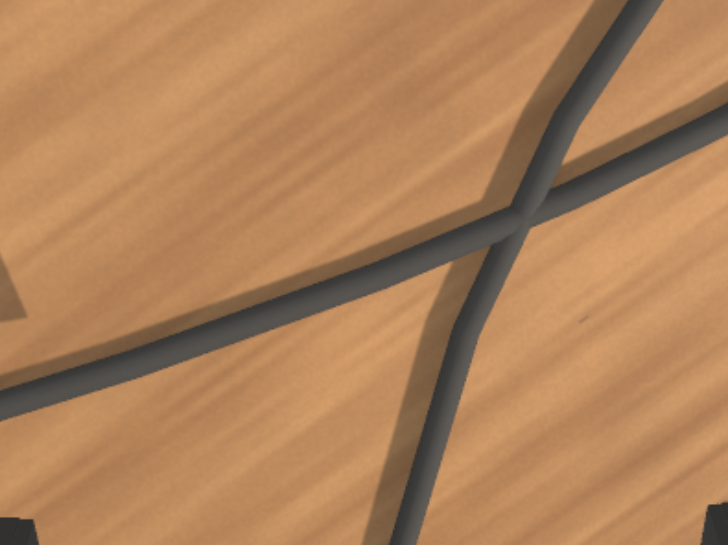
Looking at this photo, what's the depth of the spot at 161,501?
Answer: 18.8 cm
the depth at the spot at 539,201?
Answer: 17.6 cm
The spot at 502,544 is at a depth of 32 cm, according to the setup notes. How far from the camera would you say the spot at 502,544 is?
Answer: 32 cm
